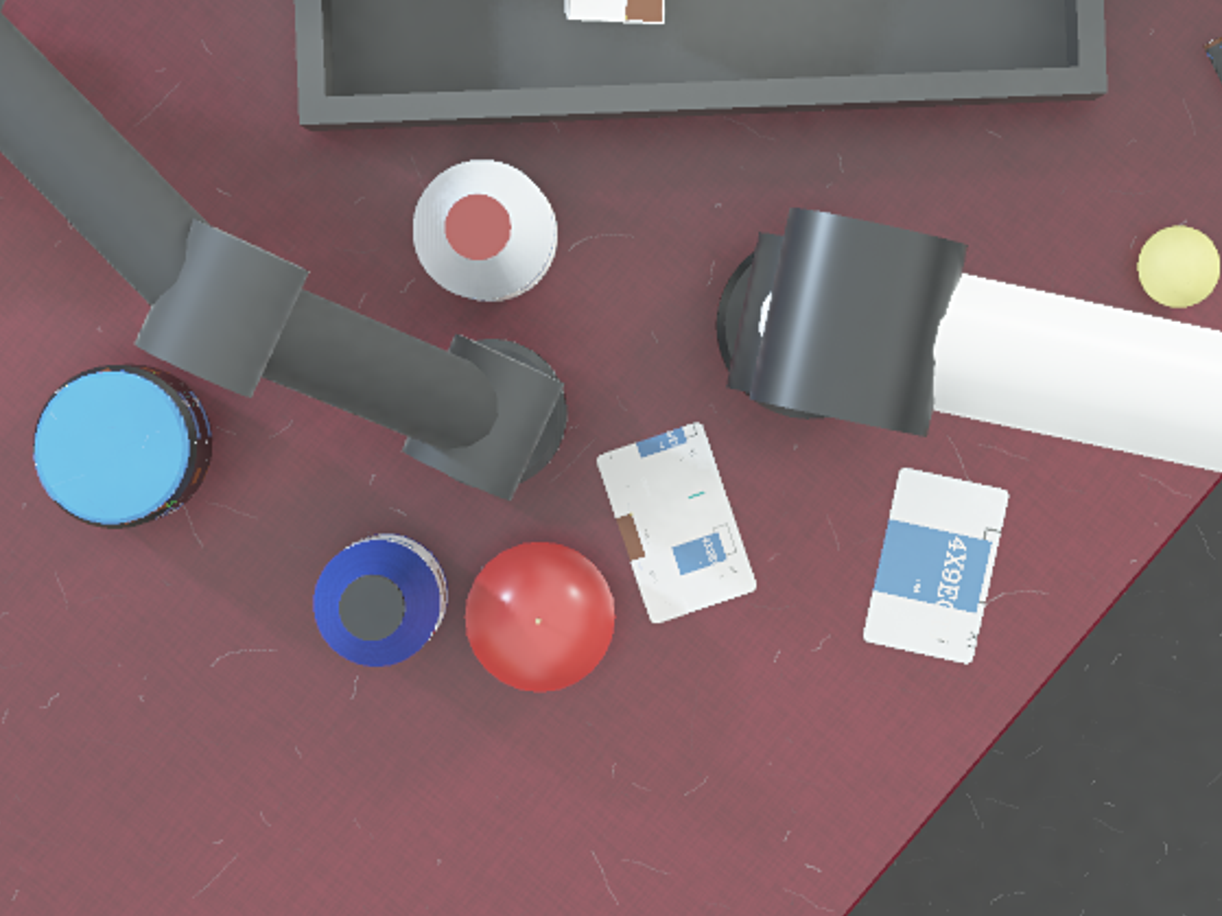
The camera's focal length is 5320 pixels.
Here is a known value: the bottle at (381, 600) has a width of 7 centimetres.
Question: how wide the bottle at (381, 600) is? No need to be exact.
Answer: The answer is 7 centimetres.

